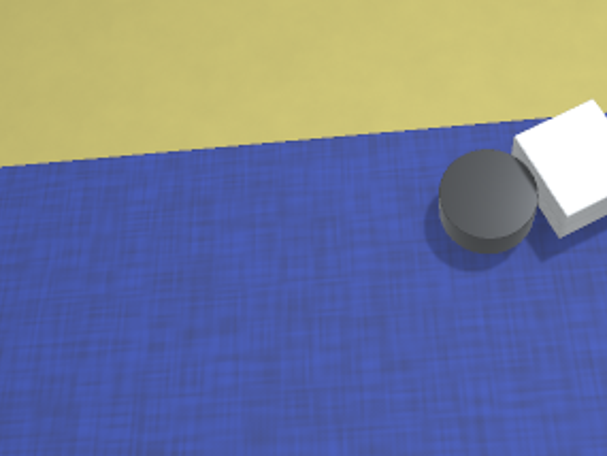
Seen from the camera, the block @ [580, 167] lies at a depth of 33.5 cm.
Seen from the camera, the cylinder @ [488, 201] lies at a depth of 34.5 cm.
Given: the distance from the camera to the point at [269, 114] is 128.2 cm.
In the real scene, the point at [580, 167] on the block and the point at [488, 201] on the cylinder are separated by 4.5 cm, point to point.
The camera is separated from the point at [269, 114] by 128.2 cm.
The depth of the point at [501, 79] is 122.8 cm.
